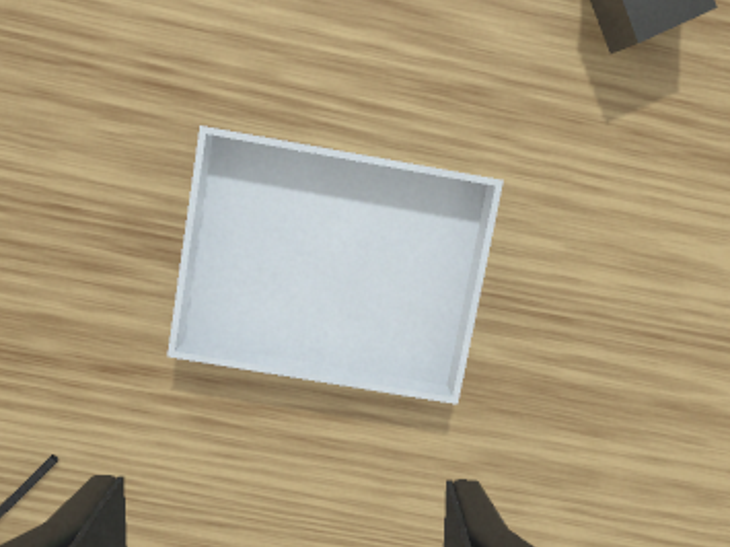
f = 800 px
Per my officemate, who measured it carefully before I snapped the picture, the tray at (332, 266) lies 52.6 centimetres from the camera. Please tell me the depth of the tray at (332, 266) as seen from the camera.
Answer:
52.6 centimetres
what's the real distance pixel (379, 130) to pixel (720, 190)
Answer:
~22.8 centimetres
